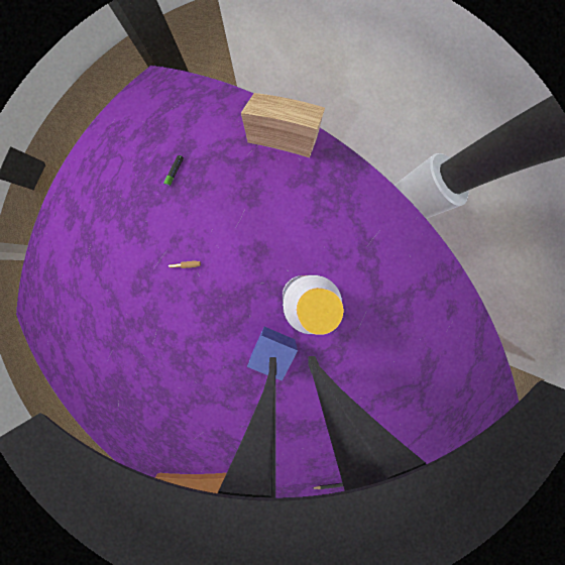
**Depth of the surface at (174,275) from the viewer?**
22.6 centimetres.

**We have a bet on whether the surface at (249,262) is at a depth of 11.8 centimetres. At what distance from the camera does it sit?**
22.7 centimetres.

